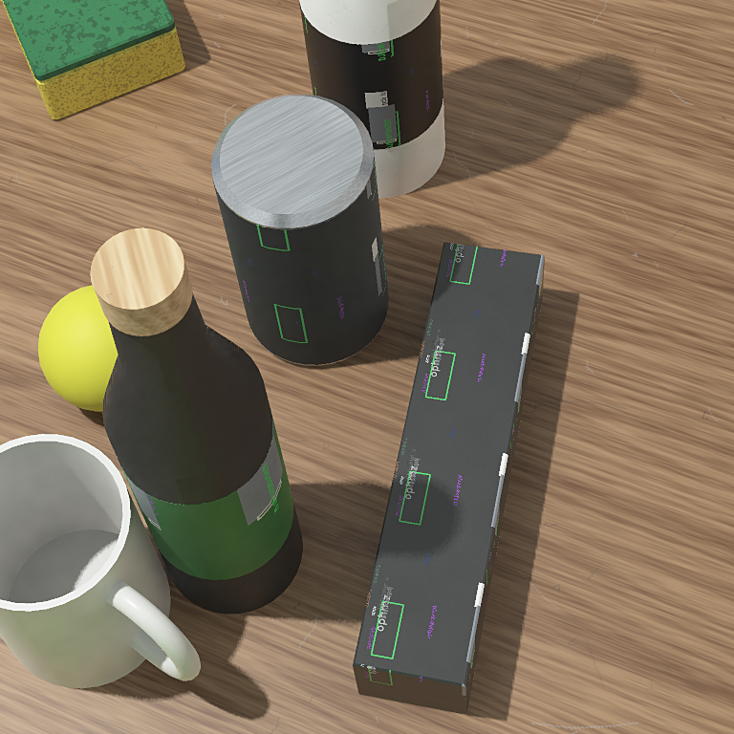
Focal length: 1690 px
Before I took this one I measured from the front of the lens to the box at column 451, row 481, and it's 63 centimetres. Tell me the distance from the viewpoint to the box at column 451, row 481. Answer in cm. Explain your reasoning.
Depth ≈ 63.0 cm (given)
So the depth is 63.0 cm.
